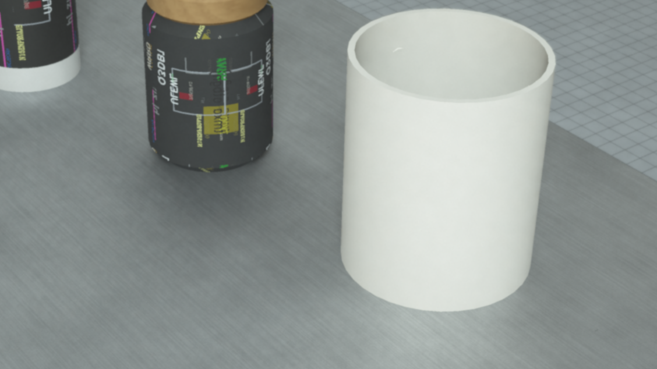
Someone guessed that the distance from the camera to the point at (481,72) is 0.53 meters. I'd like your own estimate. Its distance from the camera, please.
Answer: 0.656 meters
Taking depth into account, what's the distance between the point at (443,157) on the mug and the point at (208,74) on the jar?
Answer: 0.153 meters
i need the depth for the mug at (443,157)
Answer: 0.585 meters
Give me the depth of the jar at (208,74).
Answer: 0.687 meters
